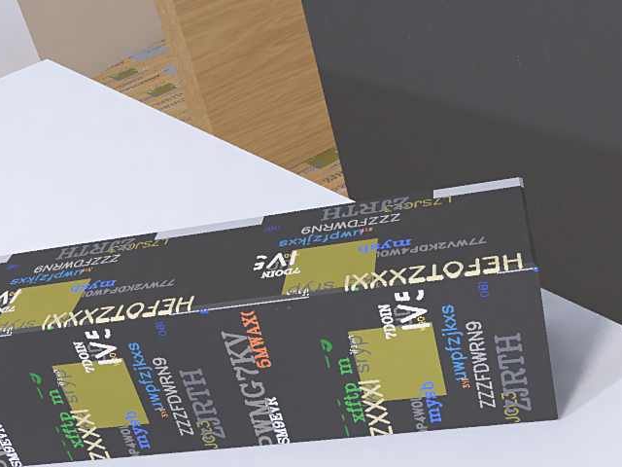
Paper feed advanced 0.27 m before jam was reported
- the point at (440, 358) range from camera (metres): 0.202
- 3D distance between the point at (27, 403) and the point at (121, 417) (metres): 0.024
